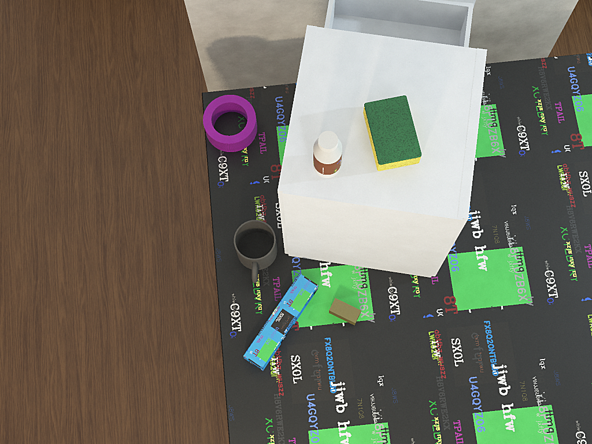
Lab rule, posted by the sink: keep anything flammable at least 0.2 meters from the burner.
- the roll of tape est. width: 0.11 meters
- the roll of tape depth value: 1.87 meters
